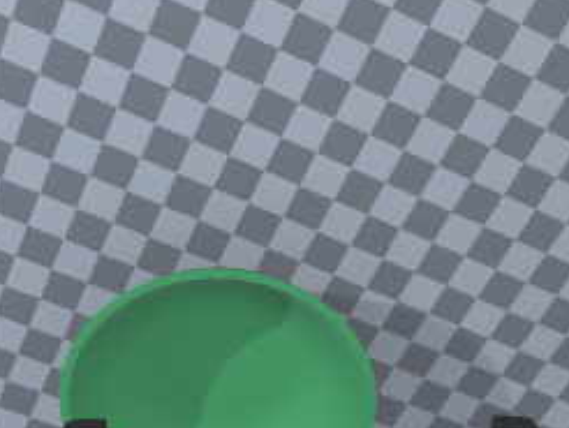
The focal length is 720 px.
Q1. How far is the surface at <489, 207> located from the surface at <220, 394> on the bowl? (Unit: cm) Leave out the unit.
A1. 11.3

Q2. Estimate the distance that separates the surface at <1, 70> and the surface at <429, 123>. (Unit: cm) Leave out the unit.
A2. 12.9

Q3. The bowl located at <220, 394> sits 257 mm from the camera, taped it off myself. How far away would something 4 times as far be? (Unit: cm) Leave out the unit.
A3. 102.8

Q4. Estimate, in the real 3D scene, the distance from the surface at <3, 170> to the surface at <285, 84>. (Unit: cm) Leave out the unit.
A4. 9.2

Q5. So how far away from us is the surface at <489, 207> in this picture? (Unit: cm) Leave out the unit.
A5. 23.3

